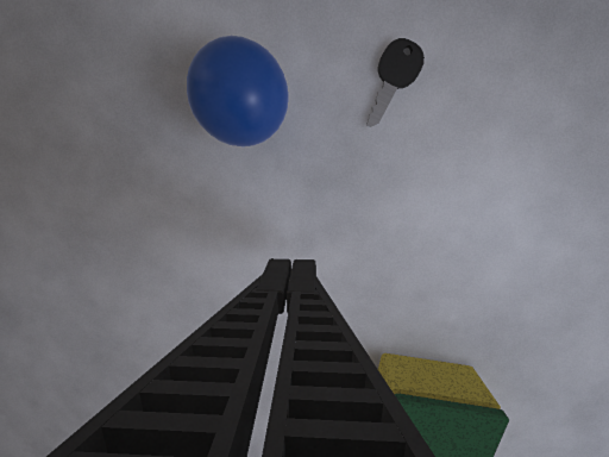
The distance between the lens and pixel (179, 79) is 0.138 metres.
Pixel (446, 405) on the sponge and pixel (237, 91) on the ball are 0.176 metres apart.
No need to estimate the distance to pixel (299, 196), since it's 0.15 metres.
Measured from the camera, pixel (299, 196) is 0.15 metres away.
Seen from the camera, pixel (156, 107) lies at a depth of 0.142 metres.
